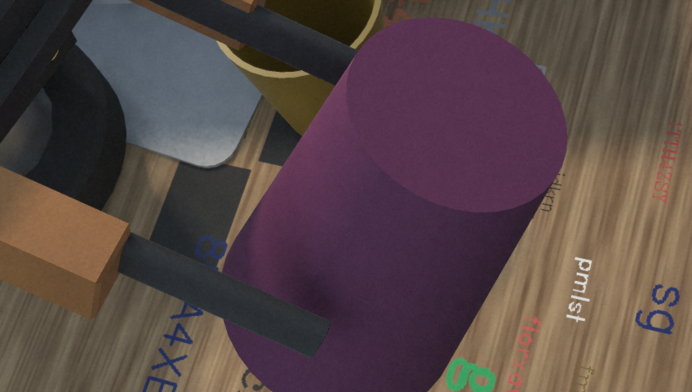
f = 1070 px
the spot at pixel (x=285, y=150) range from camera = 57.8 cm
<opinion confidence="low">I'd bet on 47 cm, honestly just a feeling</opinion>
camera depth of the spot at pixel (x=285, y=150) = 57.8 cm
